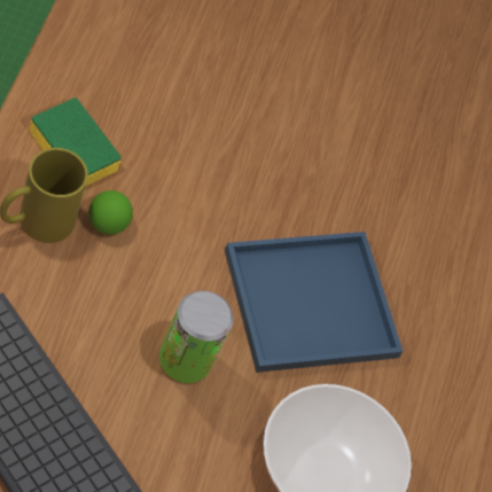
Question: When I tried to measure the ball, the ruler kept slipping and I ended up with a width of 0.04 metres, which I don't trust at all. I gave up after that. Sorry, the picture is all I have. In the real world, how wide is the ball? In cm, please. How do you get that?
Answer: Distance ~ 188.5 cm
Opposite edges: (88, 212), (132, 212)
Span in pixels = 132 - 88 = 44 px
Focal length ~ 1500 px
Actual span = distance * span in pixels / focal length = 188.5 * 44 / 1500 = 5.5 cm
